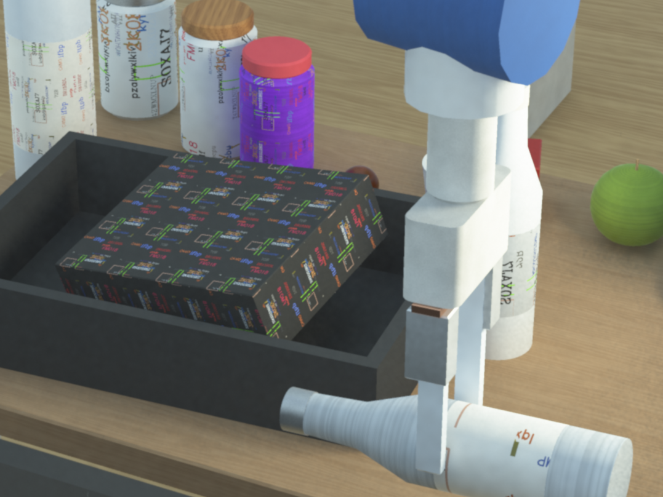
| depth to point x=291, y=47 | 1.94m |
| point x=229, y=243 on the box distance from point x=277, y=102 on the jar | 0.27m |
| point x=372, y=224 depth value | 1.72m |
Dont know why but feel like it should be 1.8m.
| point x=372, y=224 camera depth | 1.72m |
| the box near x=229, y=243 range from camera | 1.68m |
